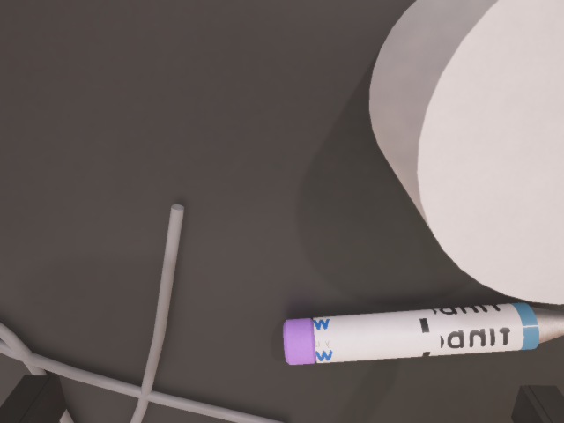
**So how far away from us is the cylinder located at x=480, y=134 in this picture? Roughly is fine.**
0.07 m.

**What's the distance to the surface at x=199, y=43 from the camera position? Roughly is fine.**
0.11 m.

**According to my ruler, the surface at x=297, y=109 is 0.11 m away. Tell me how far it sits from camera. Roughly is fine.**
0.11 m.

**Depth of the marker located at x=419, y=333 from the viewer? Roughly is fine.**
0.12 m.

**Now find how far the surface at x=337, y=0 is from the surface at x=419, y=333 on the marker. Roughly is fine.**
0.09 m.

